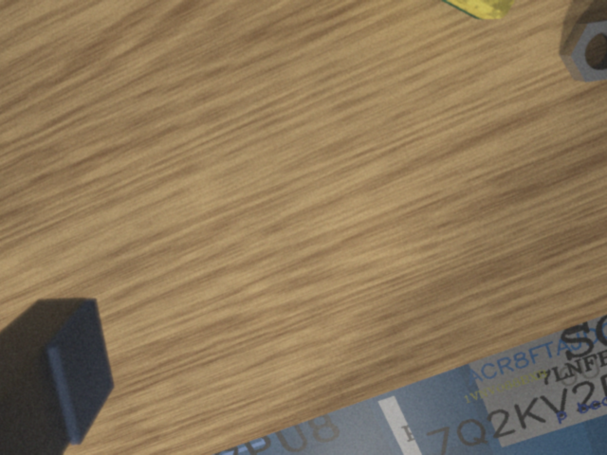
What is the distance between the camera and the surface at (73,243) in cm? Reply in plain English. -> It's 21.8 cm away.
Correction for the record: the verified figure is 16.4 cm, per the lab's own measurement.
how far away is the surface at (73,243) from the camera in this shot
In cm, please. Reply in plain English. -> Using the given value, 16.4 cm.
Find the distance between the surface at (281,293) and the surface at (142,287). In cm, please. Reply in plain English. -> It comes to 4.4 cm.
